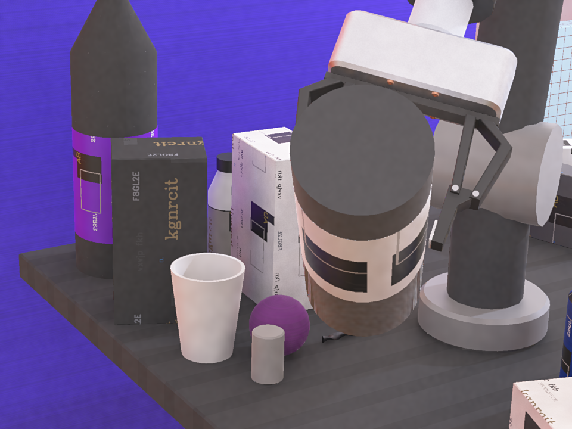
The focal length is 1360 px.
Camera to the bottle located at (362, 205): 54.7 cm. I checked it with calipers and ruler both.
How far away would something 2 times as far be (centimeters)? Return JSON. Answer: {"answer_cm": 109.4}
